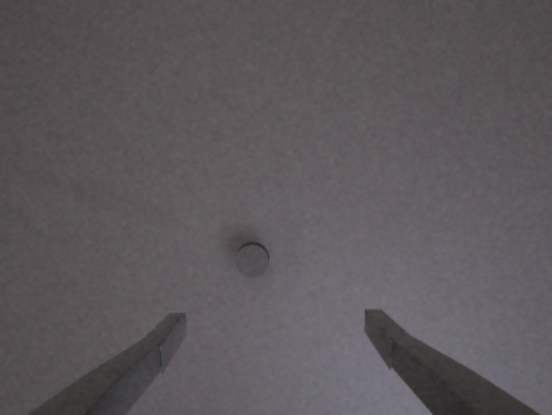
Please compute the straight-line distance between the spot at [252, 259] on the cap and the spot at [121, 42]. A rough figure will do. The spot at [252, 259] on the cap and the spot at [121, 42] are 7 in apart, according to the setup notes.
7 in
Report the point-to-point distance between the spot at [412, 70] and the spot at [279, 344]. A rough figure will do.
9 in
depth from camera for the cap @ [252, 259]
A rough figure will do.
10 in
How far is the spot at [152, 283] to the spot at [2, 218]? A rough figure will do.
5 in
